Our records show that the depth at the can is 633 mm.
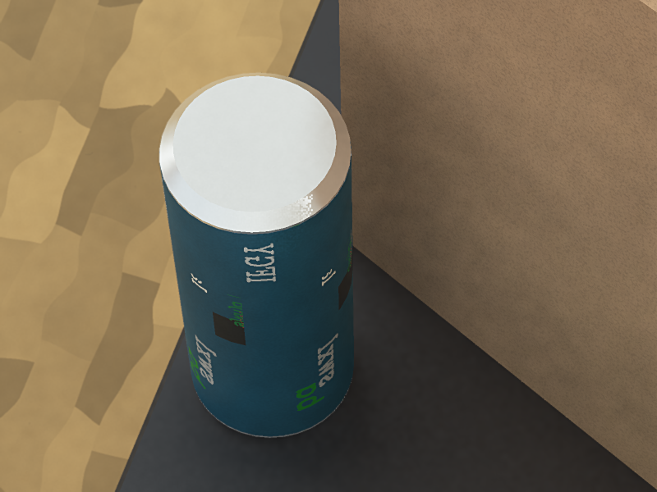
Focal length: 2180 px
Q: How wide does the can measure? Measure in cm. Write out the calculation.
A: Depth = 63.3 cm (given)
Edge pixels: (173, 257), (352, 253)
Span in the image = sqrt((352 - 173)^2 + (257 - 253)^2) = 179 px
Real span = depth * span in the image / focal length = 63.3 * 179 / 2180 = 5.2 cm
